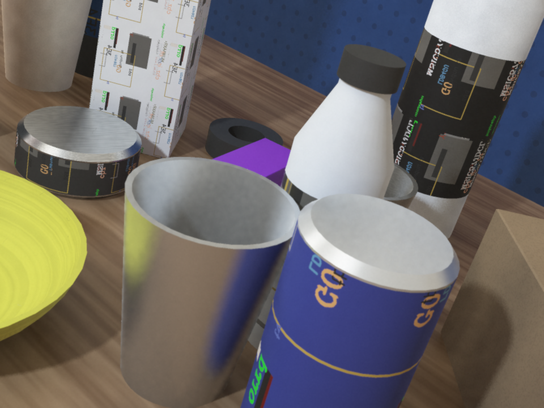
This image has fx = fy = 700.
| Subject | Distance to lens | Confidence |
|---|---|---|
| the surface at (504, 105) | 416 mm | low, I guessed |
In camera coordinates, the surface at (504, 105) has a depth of 505 mm.
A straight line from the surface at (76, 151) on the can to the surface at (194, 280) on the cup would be 208 mm long.
